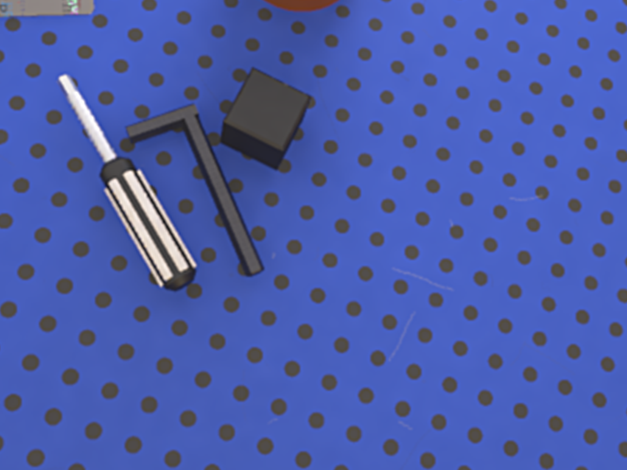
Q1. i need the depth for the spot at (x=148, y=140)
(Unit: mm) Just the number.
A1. 417

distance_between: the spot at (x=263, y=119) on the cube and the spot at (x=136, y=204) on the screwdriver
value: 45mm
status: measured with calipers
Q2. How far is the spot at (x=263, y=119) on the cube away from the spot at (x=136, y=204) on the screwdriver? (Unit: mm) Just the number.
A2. 45

